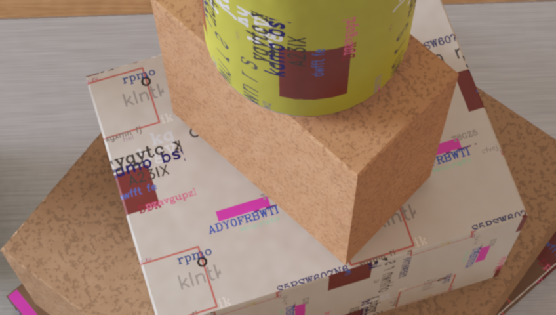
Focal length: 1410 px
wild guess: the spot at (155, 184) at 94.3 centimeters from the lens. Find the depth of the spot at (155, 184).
The camera is 54.1 centimeters from the spot at (155, 184).
